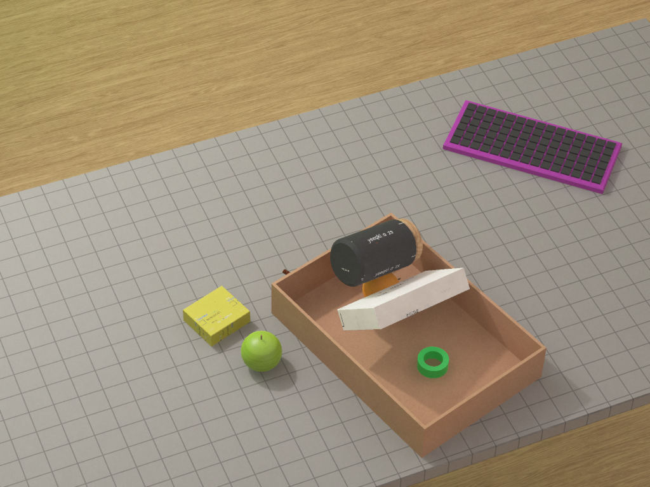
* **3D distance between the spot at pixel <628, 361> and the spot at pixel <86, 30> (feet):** 6.6
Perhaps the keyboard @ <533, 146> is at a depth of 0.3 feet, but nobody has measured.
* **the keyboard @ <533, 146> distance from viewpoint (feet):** 10.9
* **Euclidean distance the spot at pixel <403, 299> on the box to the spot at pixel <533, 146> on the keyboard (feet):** 1.8
